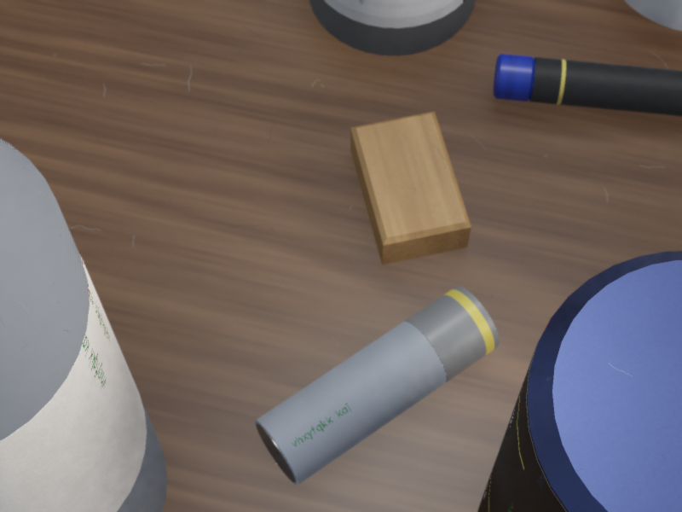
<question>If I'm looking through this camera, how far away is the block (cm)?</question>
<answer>36.2 centimetres.</answer>
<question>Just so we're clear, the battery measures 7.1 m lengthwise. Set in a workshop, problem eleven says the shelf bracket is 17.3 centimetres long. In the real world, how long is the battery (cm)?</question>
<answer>7.1 m can't be right. It looks like about 7.1 centimetres.</answer>
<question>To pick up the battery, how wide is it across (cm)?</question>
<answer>2.1 centimetres.</answer>
